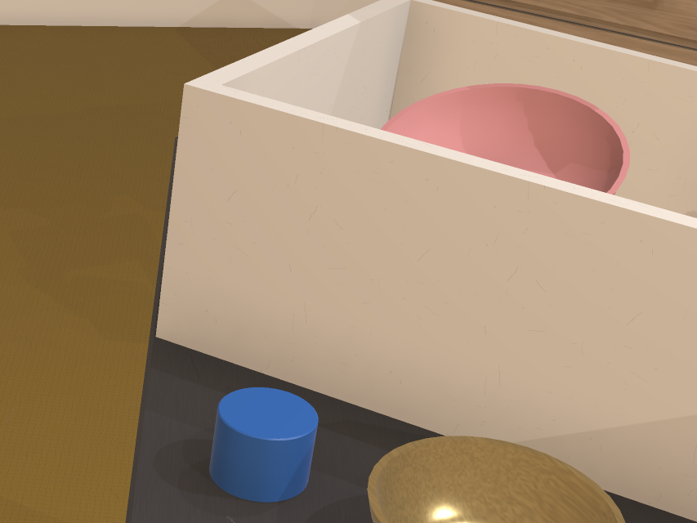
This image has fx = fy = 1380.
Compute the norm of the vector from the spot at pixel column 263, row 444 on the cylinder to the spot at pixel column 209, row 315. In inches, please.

approx. 4.6 inches

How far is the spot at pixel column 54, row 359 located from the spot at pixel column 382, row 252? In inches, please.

approx. 61.8 inches

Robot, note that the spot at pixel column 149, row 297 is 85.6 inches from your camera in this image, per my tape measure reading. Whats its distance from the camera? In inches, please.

85.6 inches

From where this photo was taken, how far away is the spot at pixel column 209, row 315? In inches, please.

approx. 22.8 inches

